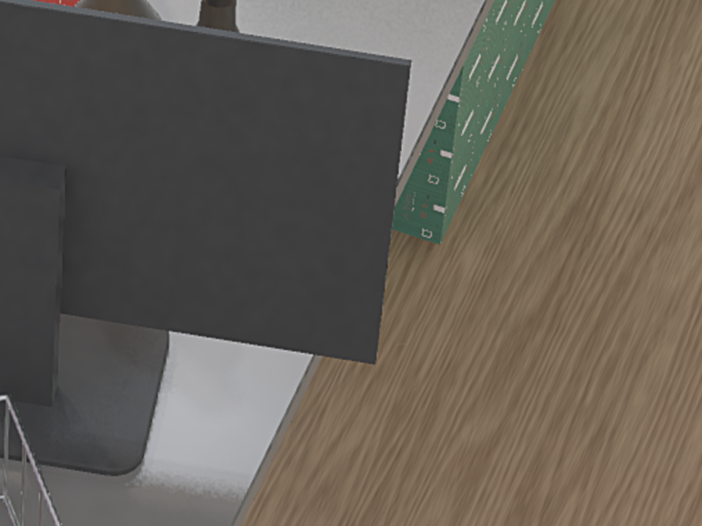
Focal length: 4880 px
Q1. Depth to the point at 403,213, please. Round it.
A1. 5.4 m.

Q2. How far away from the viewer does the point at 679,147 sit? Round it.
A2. 5.5 m.

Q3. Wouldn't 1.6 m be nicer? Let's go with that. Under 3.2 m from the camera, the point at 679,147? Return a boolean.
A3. False

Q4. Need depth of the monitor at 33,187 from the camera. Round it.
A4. 3.8 m.

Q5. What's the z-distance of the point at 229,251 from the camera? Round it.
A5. 3.9 m.

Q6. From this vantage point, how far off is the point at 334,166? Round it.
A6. 3.8 m.

